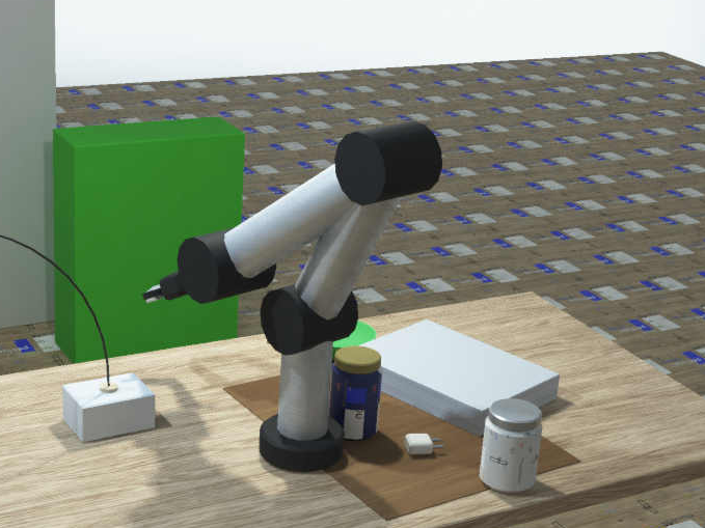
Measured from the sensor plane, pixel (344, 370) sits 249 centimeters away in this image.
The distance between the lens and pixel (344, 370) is 249 centimeters.
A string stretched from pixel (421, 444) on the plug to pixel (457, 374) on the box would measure 24 centimeters.
